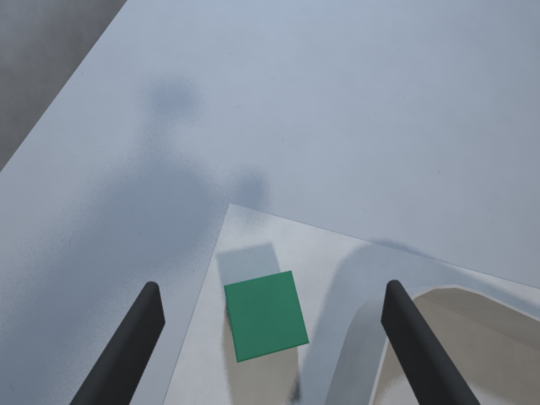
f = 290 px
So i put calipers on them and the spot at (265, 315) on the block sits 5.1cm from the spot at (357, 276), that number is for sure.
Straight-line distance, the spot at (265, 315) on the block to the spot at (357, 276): 5.1cm.
